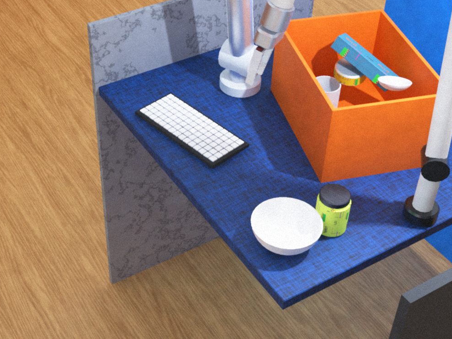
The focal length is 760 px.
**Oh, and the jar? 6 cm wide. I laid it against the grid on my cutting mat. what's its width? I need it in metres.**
0.06 metres

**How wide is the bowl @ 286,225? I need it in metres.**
0.13 metres

